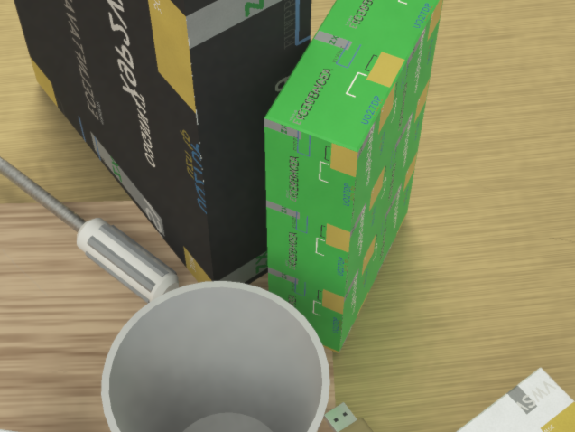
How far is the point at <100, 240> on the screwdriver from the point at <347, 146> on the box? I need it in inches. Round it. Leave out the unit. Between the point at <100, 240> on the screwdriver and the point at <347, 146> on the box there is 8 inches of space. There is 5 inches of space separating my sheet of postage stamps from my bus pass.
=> 8
